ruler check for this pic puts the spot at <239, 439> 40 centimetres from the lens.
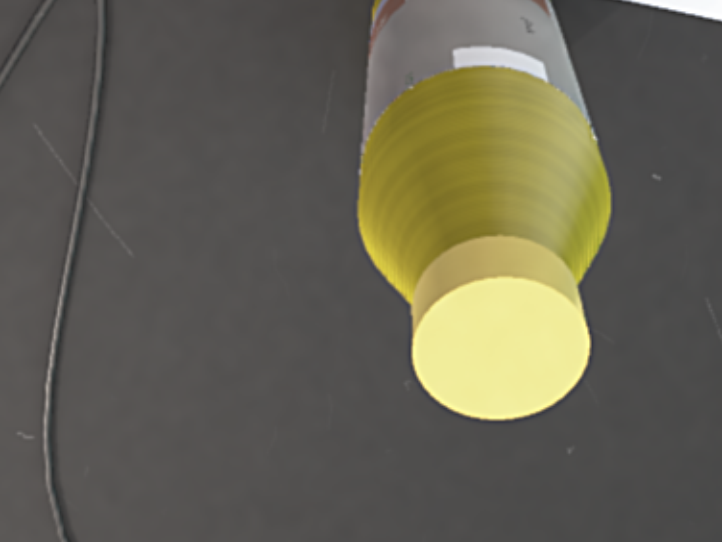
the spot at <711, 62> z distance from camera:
31 centimetres
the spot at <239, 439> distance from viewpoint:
40 centimetres
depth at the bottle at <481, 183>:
20 centimetres
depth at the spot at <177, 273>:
36 centimetres
